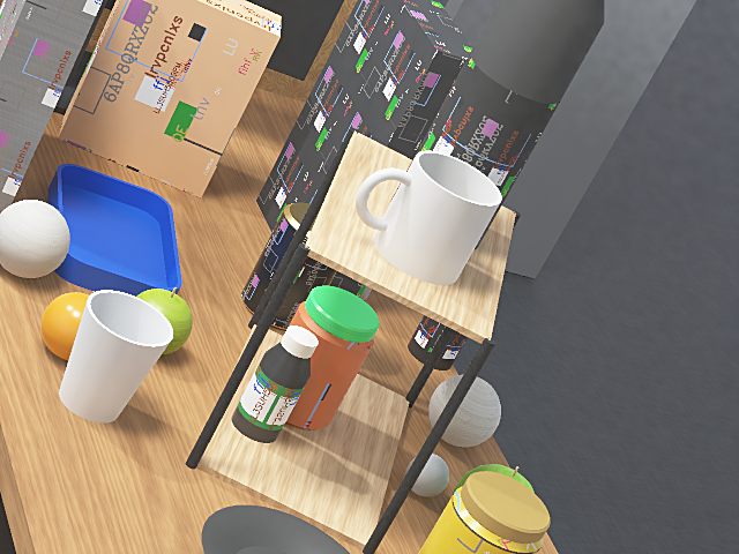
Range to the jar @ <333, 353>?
Roughly 1.93 metres from the viewpoint.
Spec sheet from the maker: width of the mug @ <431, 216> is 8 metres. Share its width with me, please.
Roughly 0.11 metres. The 8 metres figure must have the wrong number or unit.
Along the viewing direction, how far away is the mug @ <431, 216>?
About 1.78 metres from the camera.
